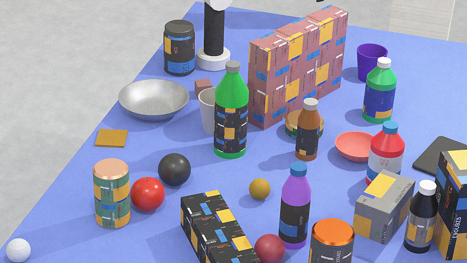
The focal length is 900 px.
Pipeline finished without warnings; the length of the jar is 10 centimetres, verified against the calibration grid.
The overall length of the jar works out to 10 centimetres.
